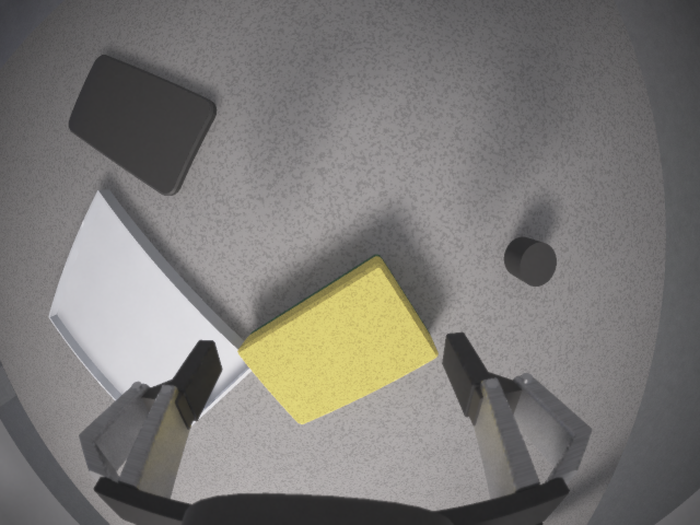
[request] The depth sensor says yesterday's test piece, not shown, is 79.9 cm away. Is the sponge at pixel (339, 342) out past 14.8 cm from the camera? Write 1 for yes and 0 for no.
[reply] 1
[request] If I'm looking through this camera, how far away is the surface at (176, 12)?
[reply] 16.1 cm
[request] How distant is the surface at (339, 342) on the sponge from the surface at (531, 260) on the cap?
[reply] 12.4 cm
